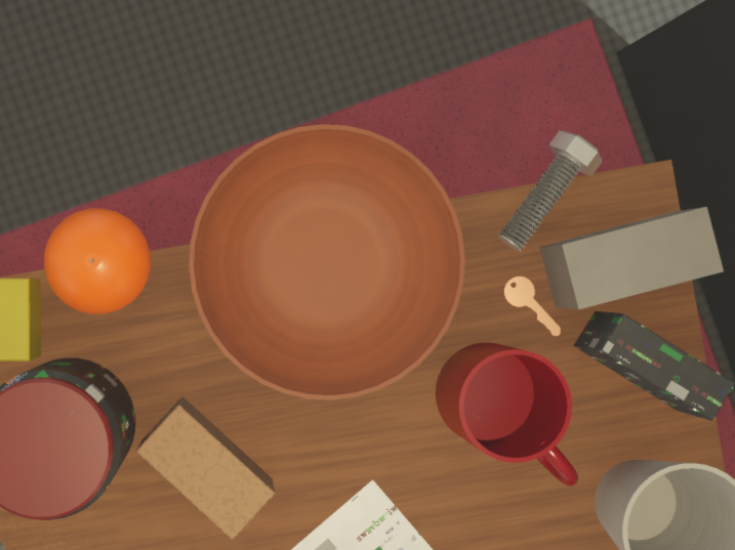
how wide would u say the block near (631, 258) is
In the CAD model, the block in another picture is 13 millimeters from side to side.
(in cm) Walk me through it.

Depth ≈ 85.1 cm
Endpoints: (622, 226), (640, 293)
Span in pixels = √((640 − 622)² + (293 − 226)²) = 69 px
Focal length ≈ 1320 px
Real span = depth × span in pixels / focal length = 85.1 × 69 / 1320 = 4.4 cm
